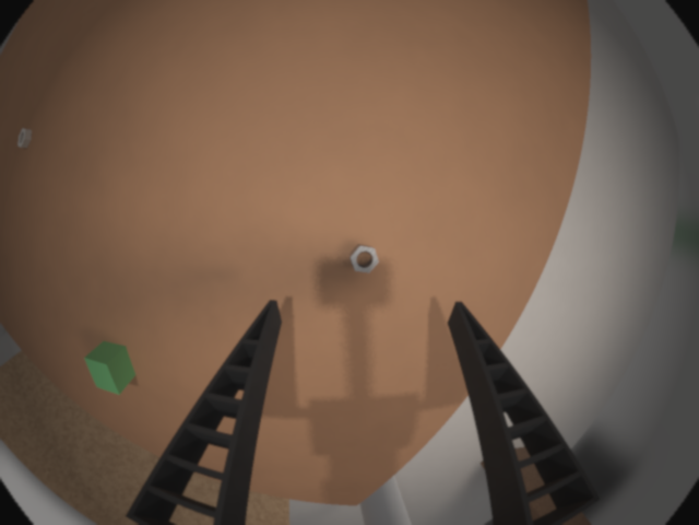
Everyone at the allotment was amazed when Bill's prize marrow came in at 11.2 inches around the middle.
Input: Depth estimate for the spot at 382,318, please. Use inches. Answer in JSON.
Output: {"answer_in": 7.1}
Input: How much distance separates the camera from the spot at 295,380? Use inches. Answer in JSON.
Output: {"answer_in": 7.2}
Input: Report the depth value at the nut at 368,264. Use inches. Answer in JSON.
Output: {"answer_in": 6.5}
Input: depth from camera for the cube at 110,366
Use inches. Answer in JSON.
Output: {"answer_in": 5}
